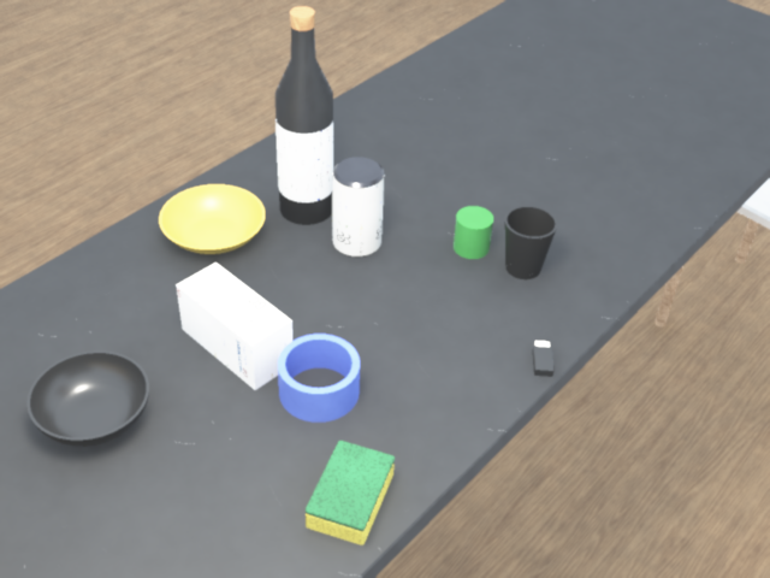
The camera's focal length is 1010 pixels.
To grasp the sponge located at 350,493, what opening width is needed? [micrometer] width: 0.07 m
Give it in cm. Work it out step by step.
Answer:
Physical span: about 7.0 cm, as given
Answer: 7.0 cm
